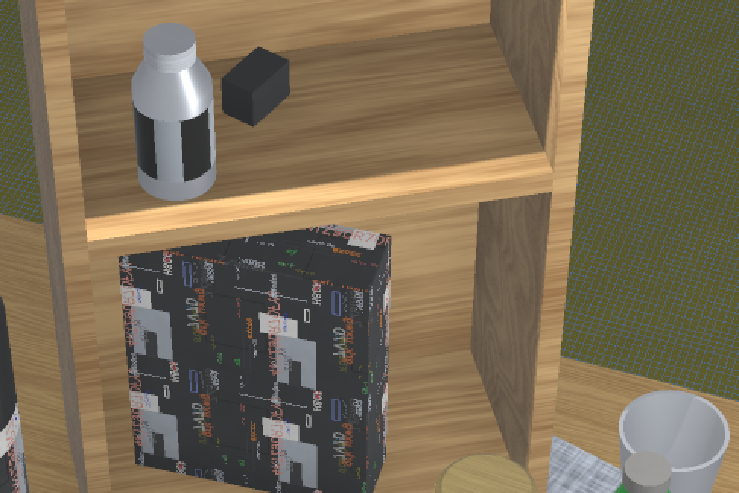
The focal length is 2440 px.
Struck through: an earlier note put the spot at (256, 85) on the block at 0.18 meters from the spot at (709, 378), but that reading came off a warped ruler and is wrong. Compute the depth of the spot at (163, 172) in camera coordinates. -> The spot at (163, 172) sits about 1.45 meters away.
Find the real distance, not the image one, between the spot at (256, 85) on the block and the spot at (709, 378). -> approx 1.26 meters
